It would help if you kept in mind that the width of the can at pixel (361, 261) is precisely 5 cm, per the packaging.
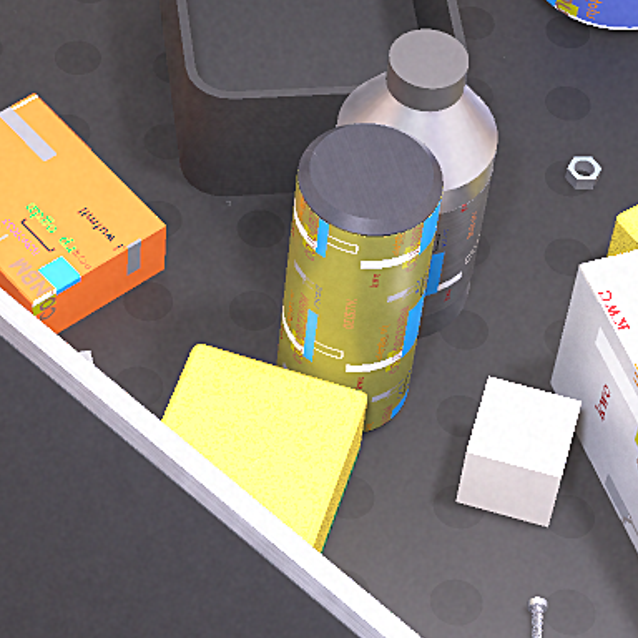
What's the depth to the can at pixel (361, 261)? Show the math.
True size ≈ 5.0 cm (given)
Endpoints: (288, 263), (424, 287)
Size in pixels = sqrt((424 - 288)^2 + (287 - 263)^2) = 138 px
Focal length ≈ 2710 px
Depth = focal length * true size / size in pixels = 2710 * 5.0 / 138 = 98.2 cm
